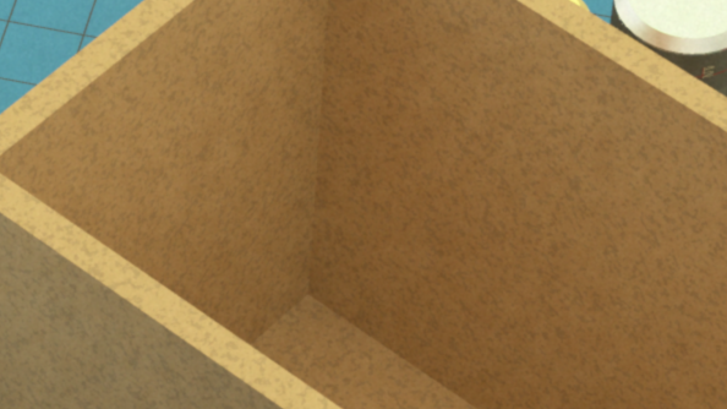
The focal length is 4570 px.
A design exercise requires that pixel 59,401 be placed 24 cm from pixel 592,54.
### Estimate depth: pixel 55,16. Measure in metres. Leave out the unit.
1.83

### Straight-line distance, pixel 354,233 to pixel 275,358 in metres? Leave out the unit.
0.06

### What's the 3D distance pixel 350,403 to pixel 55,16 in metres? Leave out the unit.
0.23

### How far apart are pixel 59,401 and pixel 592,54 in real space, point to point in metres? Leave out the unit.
0.21

